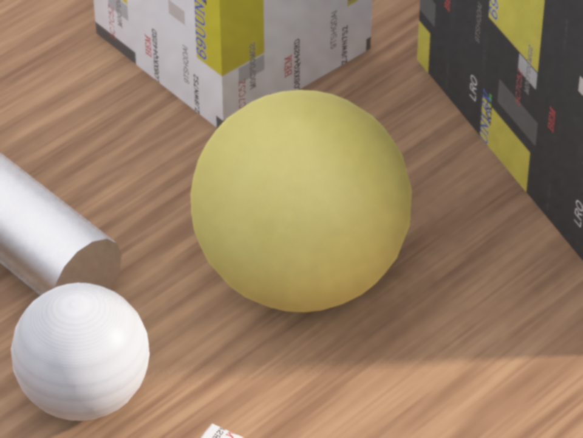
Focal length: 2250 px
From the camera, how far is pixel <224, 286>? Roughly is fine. about 0.7 meters
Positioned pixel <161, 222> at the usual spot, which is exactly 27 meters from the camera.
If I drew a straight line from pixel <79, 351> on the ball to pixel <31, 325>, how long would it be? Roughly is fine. about 0.02 meters
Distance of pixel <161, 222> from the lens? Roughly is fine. It looks closer to 0.72 meters, so I'd double-check that 27 meters.
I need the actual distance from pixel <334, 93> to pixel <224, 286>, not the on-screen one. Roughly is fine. about 0.1 meters
